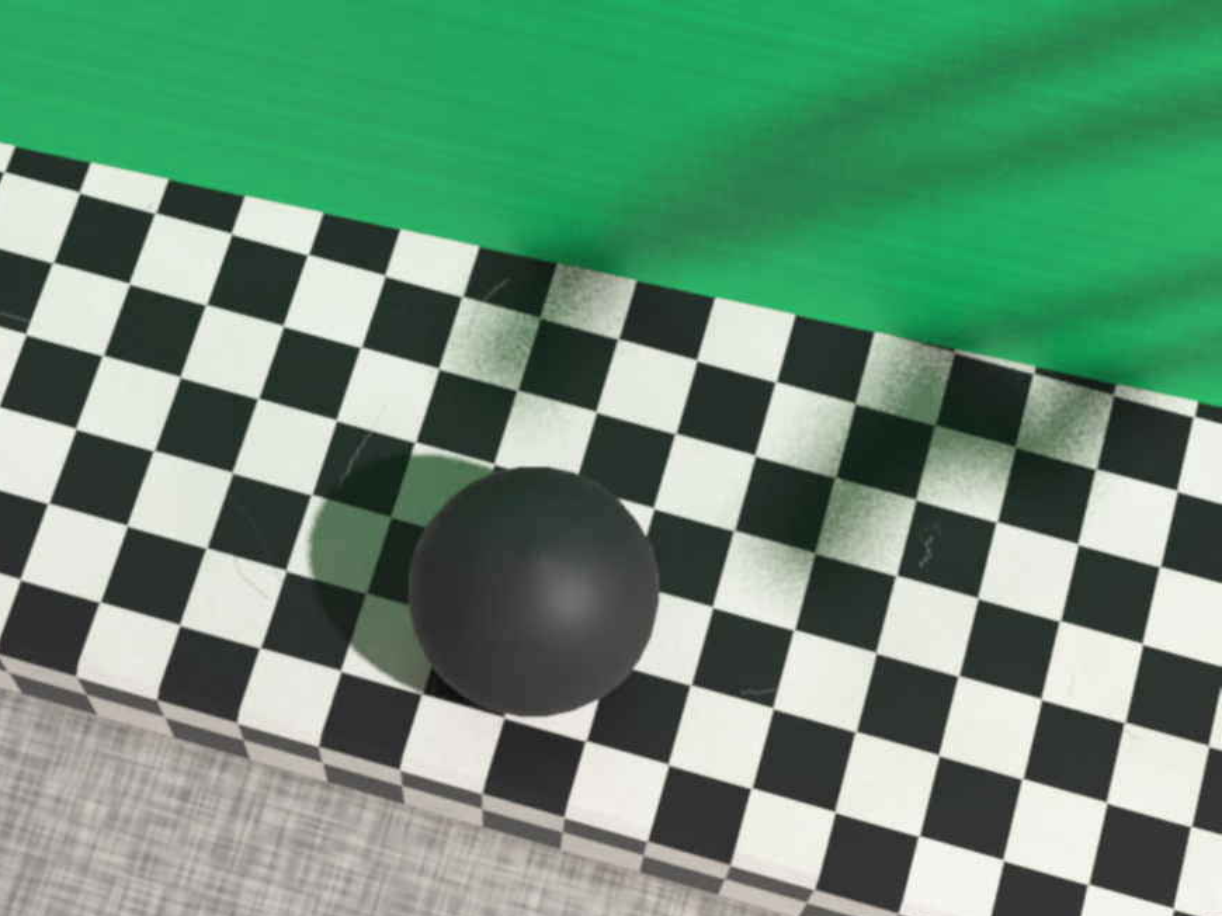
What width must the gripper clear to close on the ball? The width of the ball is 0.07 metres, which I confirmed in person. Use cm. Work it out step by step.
Physical size ≈ 7.0 cm (given)
So the width is 7.0 cm.
